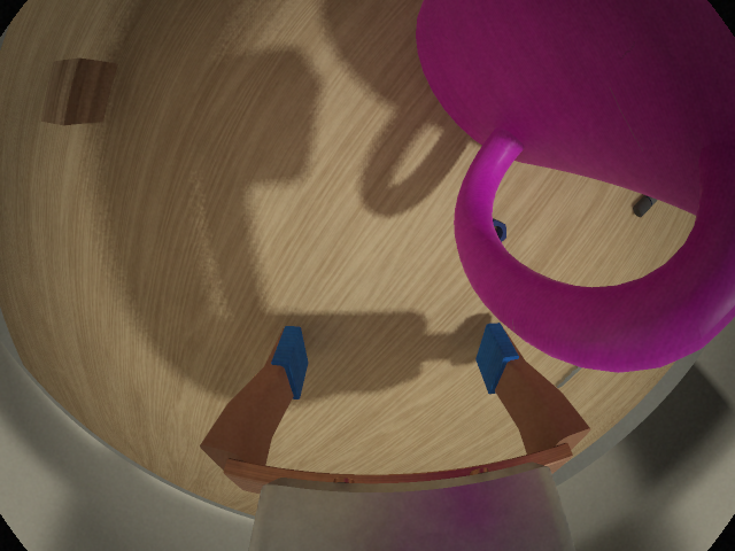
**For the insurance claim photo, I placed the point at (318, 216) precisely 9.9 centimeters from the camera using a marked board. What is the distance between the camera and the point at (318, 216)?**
9.9 centimeters

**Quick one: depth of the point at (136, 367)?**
14 centimeters

